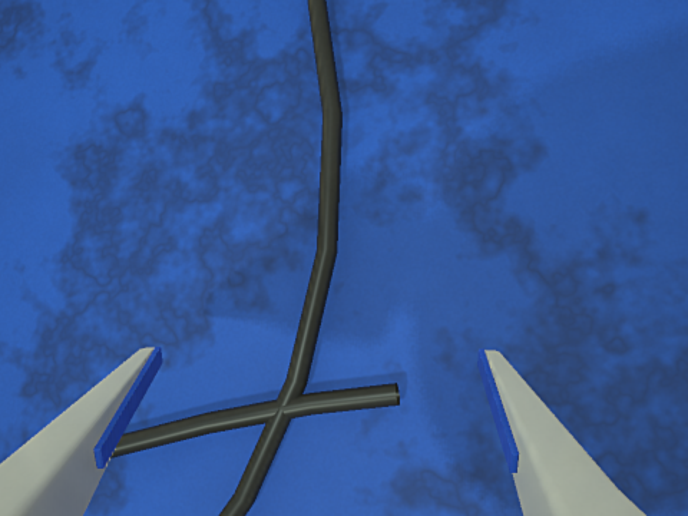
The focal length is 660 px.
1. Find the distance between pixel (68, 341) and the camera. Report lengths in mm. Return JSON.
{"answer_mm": 169}
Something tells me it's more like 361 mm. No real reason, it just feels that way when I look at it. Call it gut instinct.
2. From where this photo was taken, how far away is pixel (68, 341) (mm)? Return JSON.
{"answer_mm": 169}
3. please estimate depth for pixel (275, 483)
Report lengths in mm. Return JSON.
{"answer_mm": 149}
